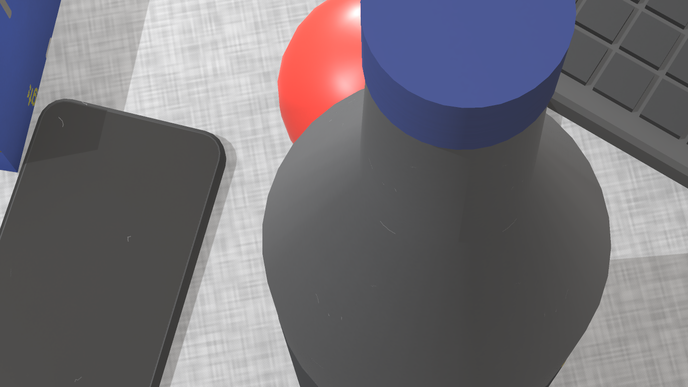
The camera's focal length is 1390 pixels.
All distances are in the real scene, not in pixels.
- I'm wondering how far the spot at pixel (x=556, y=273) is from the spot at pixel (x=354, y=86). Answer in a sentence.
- Going straight from the spot at pixel (x=354, y=86) to the spot at pixel (x=556, y=273) covers 18.3 centimeters.
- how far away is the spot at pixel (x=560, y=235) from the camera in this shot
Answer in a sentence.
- In camera coordinates, the spot at pixel (x=560, y=235) has a depth of 27 centimeters.
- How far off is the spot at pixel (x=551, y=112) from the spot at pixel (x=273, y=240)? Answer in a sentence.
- The spot at pixel (x=273, y=240) and the spot at pixel (x=551, y=112) are 23.5 centimeters apart.
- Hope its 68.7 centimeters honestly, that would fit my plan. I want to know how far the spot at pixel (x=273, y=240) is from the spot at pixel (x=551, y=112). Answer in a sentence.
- Measured point to point, the spot at pixel (x=273, y=240) and the spot at pixel (x=551, y=112) are 23.5 centimeters apart.
